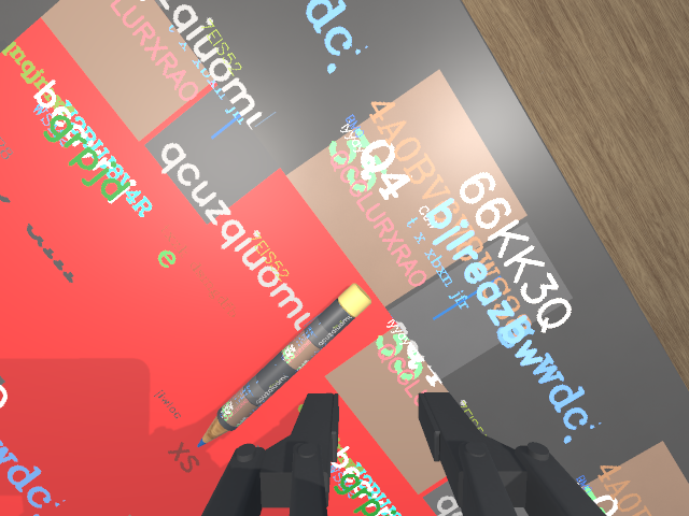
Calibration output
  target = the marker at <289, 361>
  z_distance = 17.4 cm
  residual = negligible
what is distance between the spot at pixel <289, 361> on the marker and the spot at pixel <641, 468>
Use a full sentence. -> The vector from the spot at pixel <289, 361> on the marker to the spot at pixel <641, 468> has a length of 22.4 cm.
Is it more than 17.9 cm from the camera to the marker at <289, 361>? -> No
